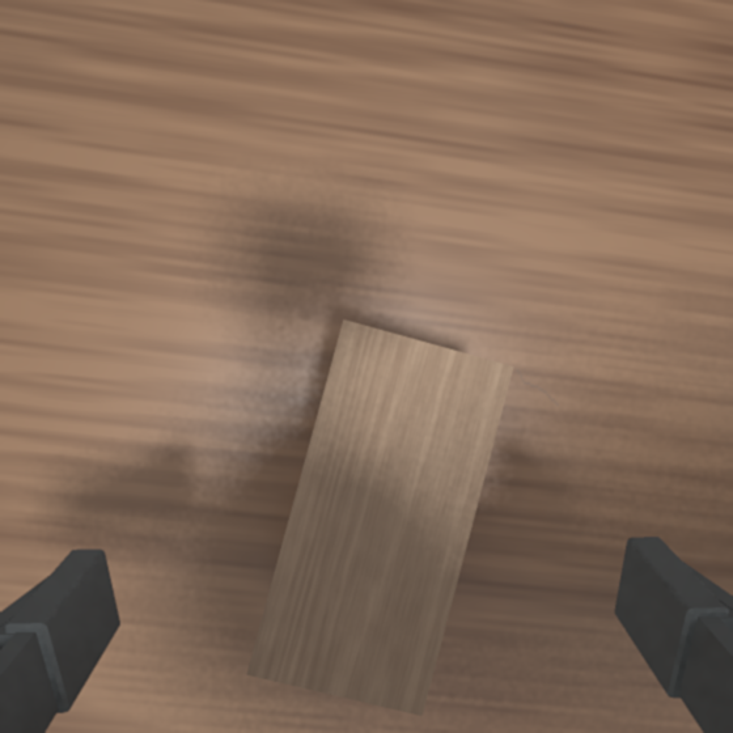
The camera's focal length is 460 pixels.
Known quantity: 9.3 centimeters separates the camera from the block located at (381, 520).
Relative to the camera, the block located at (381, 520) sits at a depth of 9.3 centimeters.
